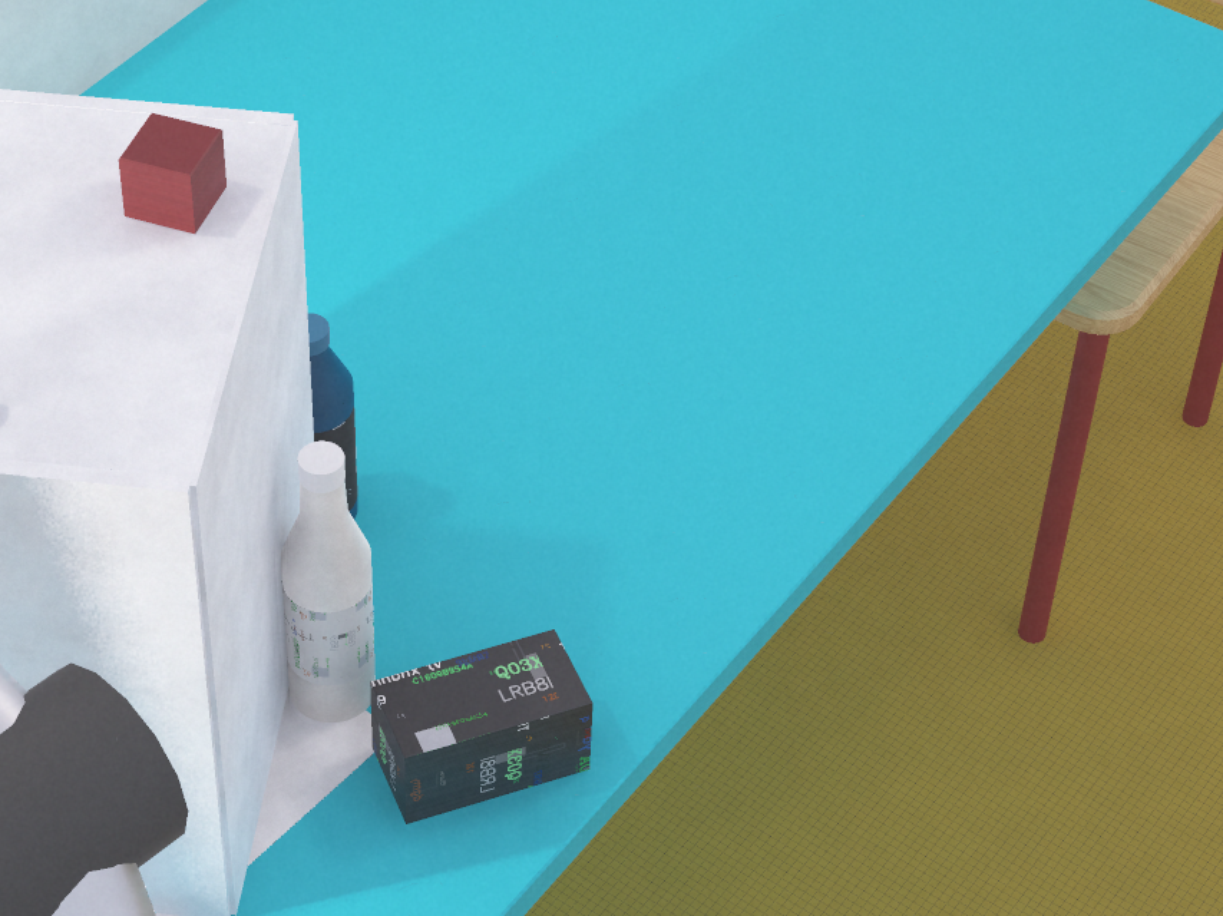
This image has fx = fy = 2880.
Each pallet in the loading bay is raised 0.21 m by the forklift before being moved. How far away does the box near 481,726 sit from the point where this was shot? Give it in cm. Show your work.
Actual span ≈ 9.7 cm
Edge pixels: (461, 655), (503, 794)
Apparent span = √((503 − 461)² + (794 − 655)²) = 145 px
Distance = focal length × actual span / apparent span = 2880 × 9.7 / 145 = 192.7 cm
